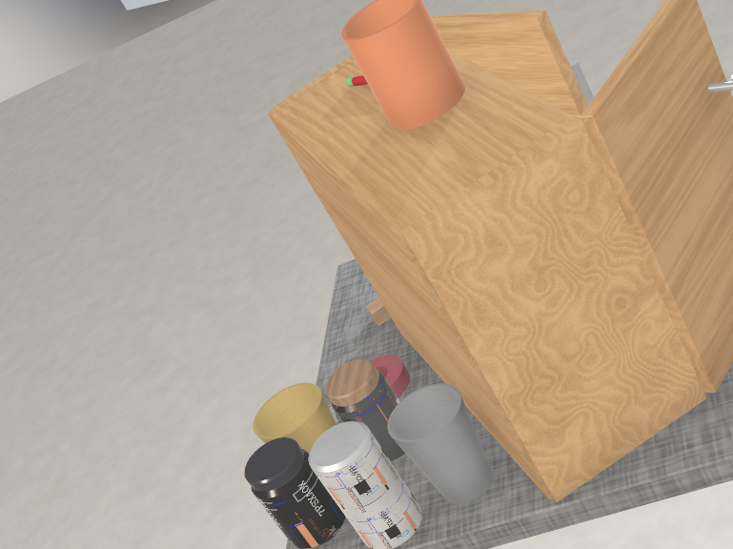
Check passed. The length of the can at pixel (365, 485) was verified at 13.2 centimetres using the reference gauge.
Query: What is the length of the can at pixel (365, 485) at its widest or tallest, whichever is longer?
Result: 13.2 centimetres
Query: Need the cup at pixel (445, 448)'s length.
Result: 11.9 centimetres
